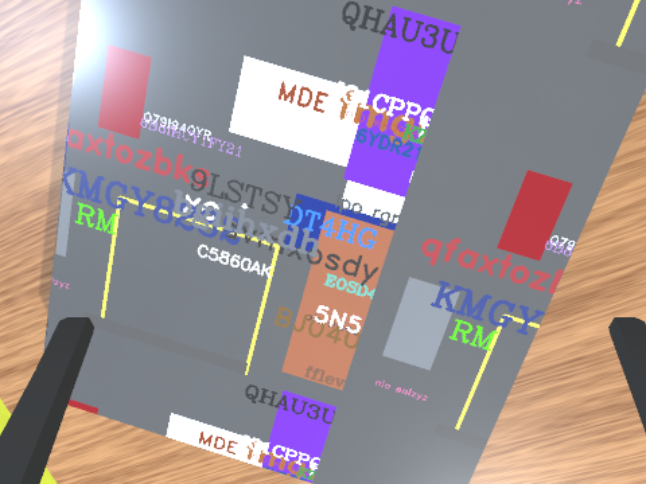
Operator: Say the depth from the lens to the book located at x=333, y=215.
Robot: 16.8 cm
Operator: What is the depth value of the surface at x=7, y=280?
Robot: 21.9 cm
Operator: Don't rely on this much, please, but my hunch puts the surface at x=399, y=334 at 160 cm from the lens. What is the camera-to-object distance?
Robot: 17.7 cm
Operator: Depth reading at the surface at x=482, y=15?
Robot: 14.5 cm
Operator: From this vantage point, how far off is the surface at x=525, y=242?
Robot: 16.1 cm
